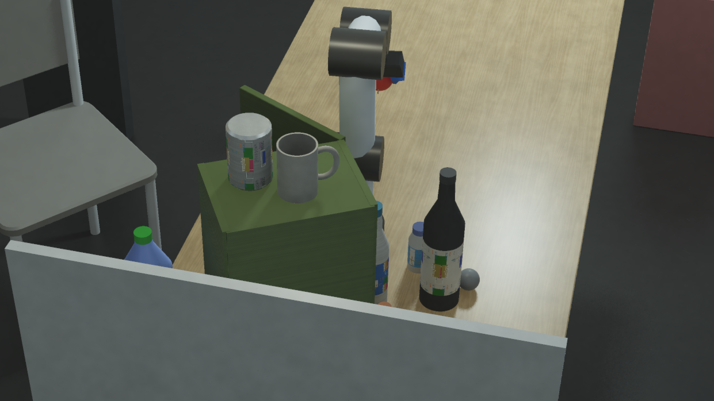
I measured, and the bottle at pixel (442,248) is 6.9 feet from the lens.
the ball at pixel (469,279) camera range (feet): 7.2
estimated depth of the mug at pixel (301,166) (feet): 6
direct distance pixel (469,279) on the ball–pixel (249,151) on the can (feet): 1.7
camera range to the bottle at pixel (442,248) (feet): 6.9
